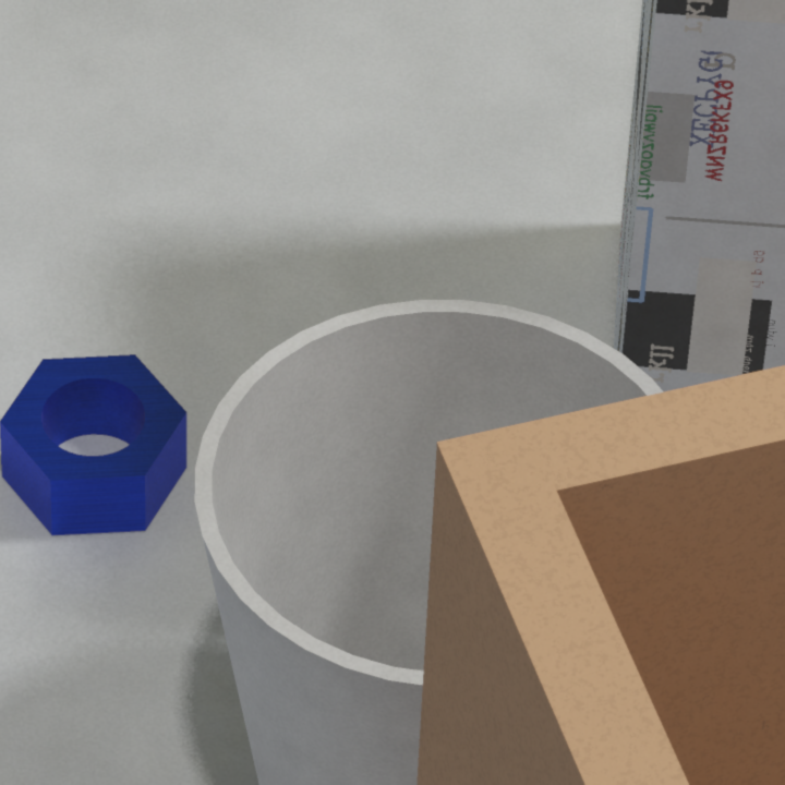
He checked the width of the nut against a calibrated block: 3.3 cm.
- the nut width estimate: 3.3 cm
